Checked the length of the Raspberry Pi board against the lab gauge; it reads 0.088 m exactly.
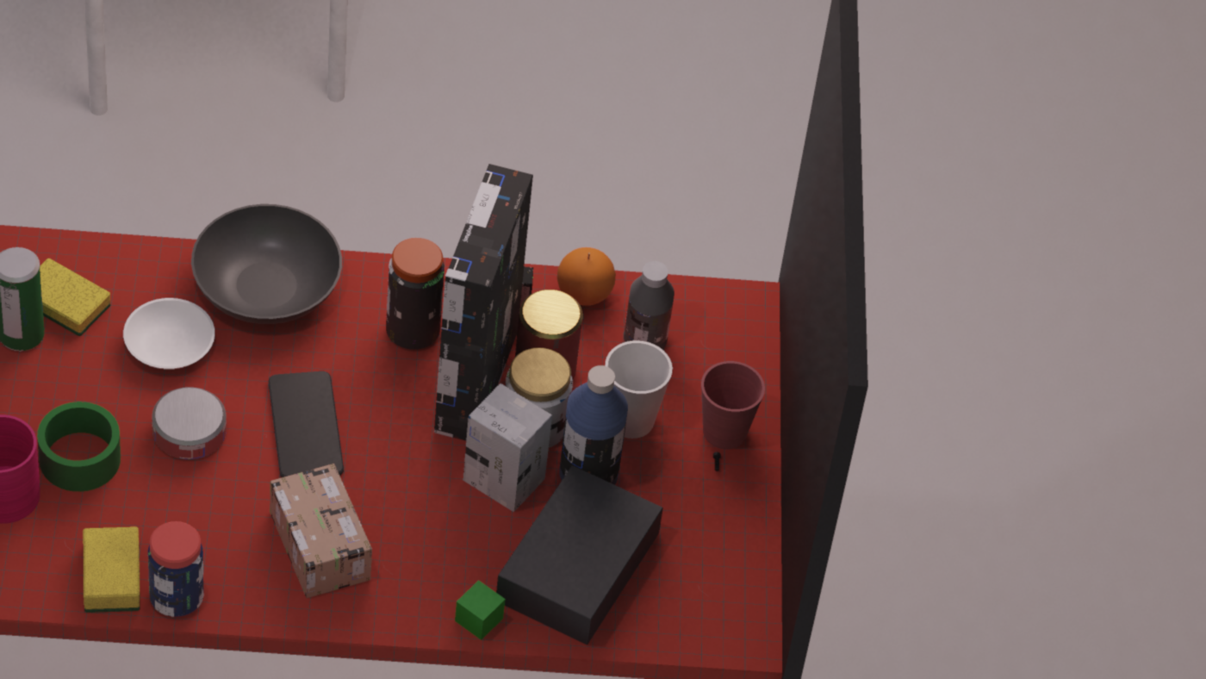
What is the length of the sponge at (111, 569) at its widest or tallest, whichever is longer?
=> 0.1 m
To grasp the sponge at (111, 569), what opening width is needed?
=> 0.06 m
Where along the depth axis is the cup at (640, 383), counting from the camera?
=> 4.05 m
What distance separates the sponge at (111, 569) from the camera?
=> 3.83 m
